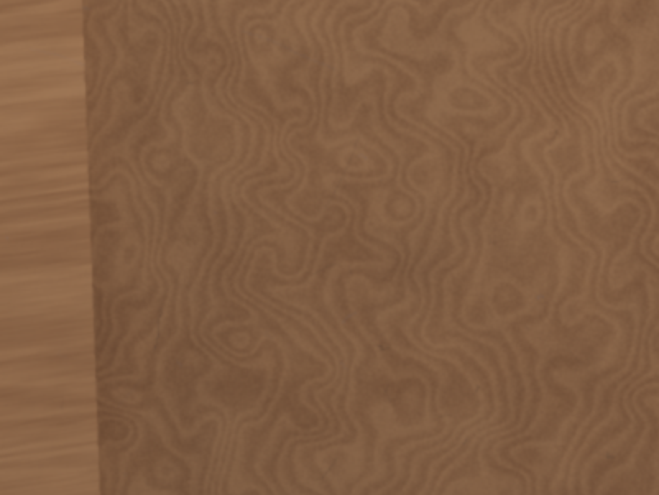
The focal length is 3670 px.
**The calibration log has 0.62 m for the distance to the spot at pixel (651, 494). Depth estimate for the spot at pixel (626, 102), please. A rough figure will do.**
0.6 m

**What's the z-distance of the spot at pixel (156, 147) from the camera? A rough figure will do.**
0.61 m

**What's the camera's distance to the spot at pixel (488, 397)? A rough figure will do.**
0.62 m

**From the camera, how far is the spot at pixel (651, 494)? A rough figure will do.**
0.62 m

